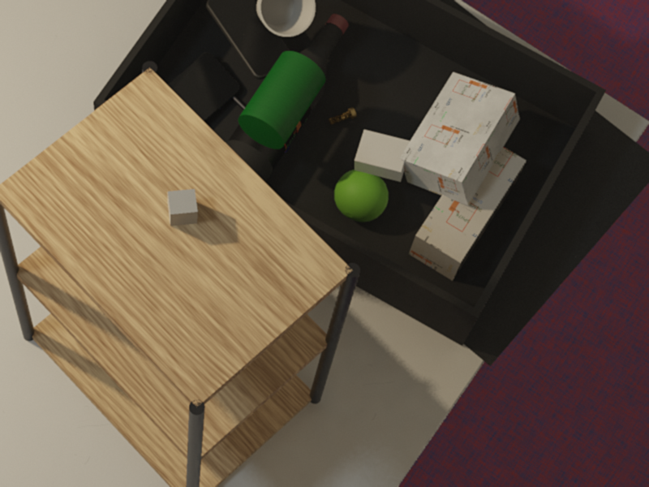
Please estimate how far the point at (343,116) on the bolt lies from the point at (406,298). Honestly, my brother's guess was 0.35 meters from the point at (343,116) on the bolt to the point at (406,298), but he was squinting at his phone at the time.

0.31 meters

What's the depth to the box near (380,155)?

2.2 meters

